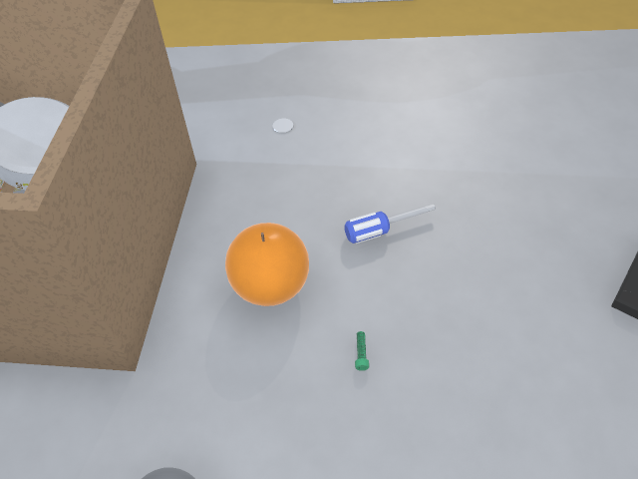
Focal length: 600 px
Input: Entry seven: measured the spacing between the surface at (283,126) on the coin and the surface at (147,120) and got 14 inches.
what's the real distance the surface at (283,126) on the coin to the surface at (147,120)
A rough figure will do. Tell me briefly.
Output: I get 14 inches.
